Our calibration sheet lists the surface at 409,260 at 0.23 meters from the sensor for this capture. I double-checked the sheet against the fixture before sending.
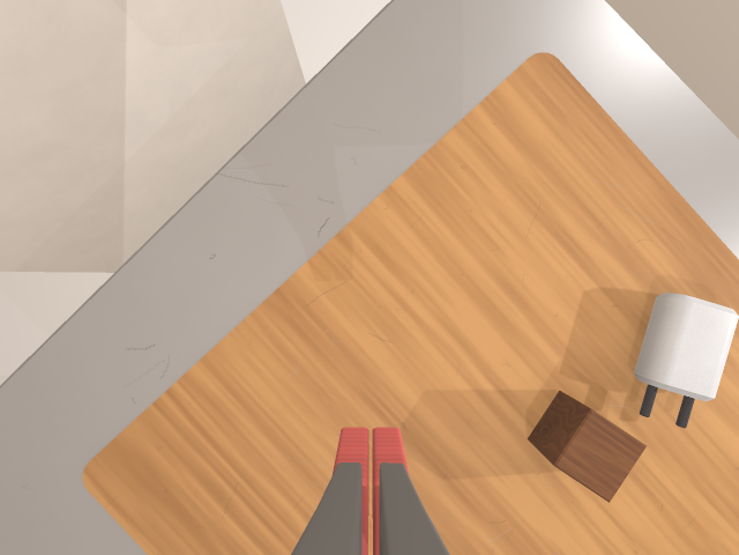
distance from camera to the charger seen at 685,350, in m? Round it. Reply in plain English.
That's 0.21 meters.
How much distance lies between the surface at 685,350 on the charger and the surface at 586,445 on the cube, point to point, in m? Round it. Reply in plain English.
0.07 meters
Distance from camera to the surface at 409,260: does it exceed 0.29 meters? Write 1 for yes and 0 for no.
0
